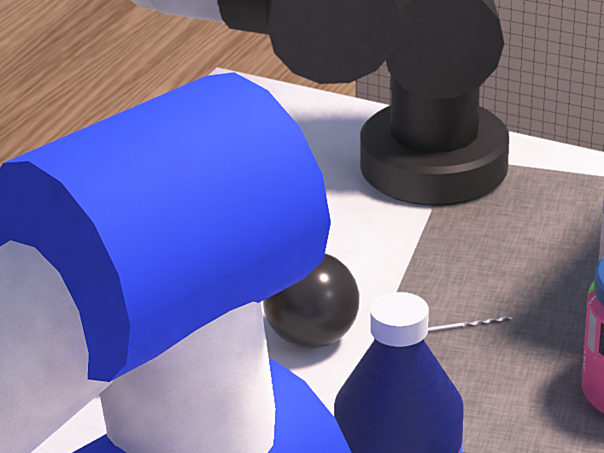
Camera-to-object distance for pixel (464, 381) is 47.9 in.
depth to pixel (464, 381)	47.9 in
